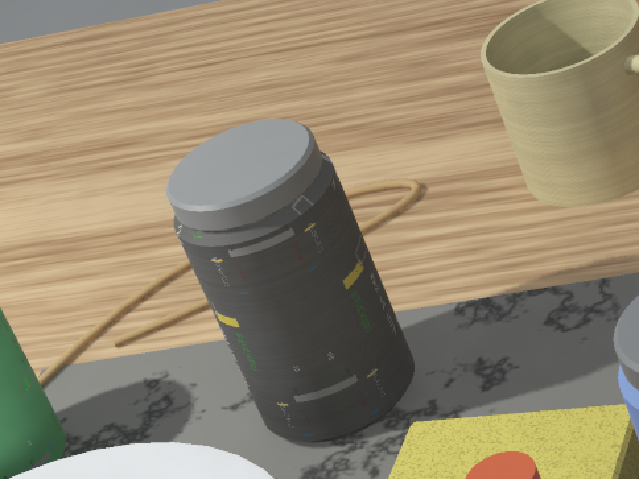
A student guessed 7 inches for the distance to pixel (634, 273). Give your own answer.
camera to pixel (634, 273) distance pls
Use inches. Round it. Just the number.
47

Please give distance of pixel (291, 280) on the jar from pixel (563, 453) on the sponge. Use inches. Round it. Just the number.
6

